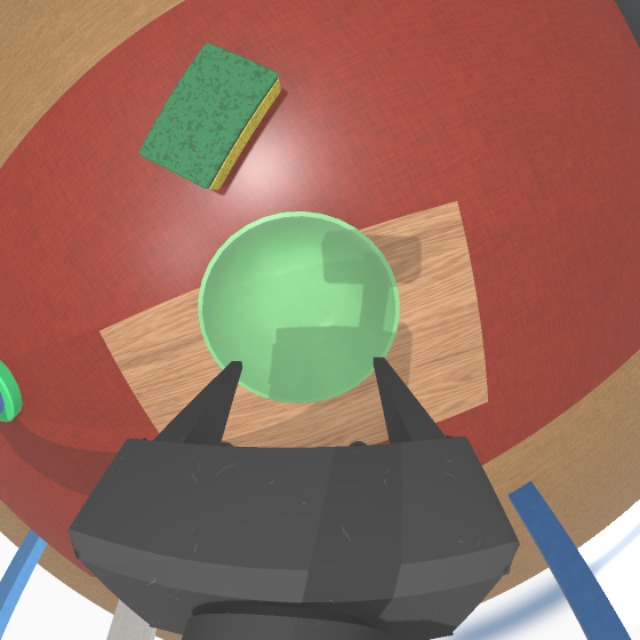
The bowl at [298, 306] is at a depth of 26.3cm.
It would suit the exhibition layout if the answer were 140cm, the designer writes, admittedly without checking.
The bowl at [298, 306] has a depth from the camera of 26.3cm.
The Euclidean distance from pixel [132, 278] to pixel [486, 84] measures 34.6cm.
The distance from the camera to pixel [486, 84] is 20.8cm.
